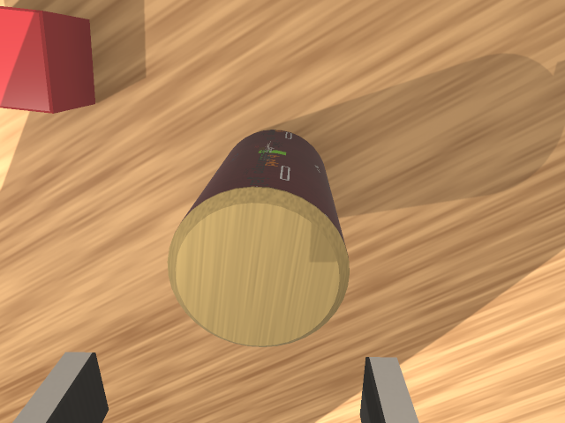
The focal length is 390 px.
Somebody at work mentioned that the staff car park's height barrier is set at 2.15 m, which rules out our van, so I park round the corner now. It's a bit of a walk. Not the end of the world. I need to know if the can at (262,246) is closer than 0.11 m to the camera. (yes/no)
No

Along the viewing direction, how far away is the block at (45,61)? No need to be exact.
Close to 0.19 m.

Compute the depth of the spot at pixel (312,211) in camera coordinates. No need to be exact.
0.13 m, roughly.

